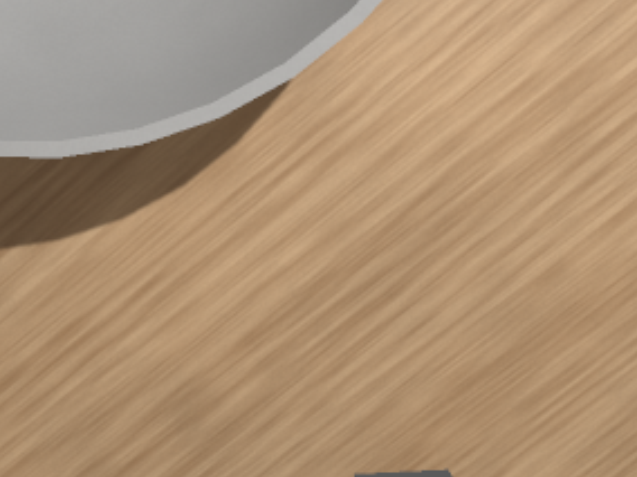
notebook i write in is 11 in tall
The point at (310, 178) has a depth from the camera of 10 in.
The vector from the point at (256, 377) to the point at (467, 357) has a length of 2 in.
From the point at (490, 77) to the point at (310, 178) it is 2 in.
